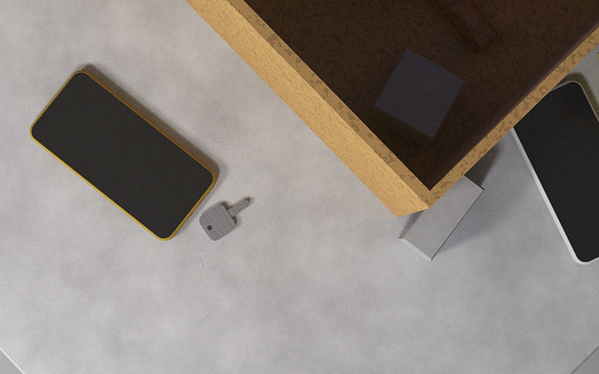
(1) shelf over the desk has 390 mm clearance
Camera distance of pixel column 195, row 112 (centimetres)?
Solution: 82.1 centimetres.
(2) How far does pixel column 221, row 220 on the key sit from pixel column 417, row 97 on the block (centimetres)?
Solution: 18.7 centimetres.
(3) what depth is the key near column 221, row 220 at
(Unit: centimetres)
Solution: 81.2 centimetres.
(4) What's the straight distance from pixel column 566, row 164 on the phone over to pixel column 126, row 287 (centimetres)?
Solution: 37 centimetres.
